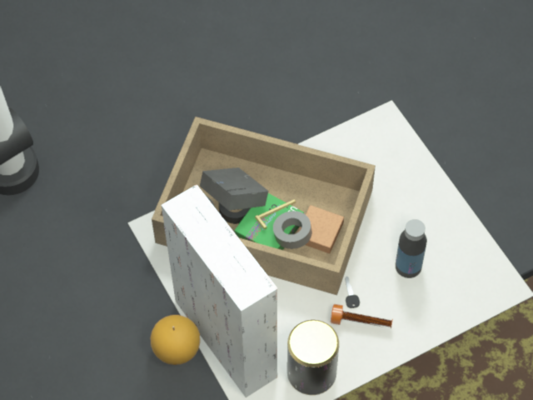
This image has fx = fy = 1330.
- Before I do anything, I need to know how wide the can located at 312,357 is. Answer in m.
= 0.07
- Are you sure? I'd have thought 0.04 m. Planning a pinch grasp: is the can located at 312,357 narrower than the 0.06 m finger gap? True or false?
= False
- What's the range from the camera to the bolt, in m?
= 2.01
